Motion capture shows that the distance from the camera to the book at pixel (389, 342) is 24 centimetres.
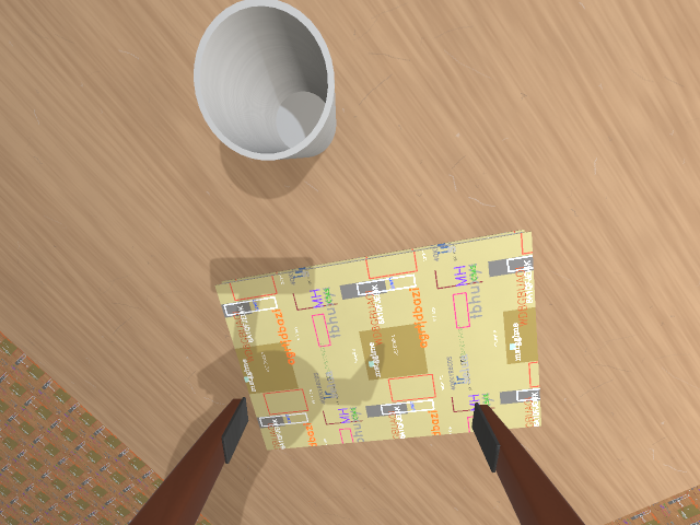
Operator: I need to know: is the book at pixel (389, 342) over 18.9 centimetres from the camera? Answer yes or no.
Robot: Yes
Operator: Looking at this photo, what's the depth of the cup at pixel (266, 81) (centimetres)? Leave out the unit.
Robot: 18
